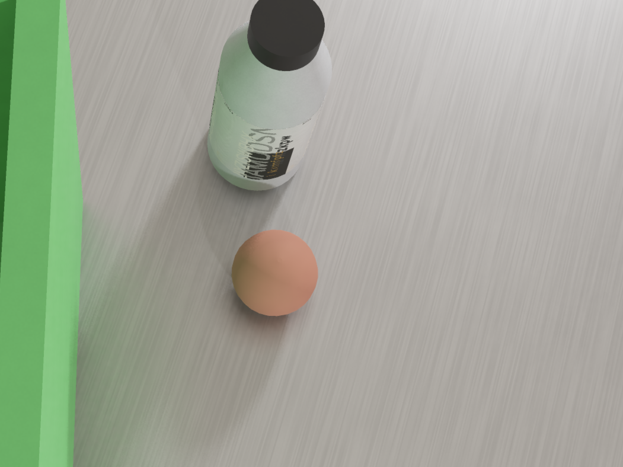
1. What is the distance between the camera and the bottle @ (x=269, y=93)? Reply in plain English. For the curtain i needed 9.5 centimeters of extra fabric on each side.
Looks like 52.3 centimeters.
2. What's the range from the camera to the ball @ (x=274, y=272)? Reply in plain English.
The ball @ (x=274, y=272) sits about 56.3 centimeters away.
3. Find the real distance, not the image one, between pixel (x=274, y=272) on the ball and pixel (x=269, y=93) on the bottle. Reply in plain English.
Looks like 8.5 centimeters.
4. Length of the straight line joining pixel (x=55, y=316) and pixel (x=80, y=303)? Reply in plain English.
approx 18.2 centimeters
